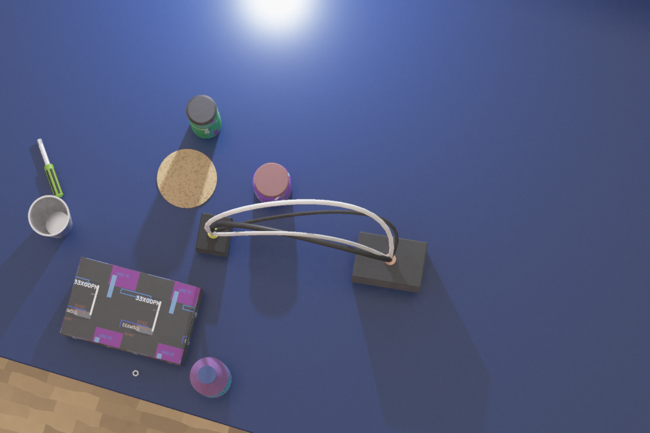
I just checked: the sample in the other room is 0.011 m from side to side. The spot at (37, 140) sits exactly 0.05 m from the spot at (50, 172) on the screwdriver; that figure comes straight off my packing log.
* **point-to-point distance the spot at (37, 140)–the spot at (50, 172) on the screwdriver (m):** 0.05
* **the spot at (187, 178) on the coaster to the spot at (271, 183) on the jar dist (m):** 0.14
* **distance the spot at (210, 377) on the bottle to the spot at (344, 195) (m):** 0.34
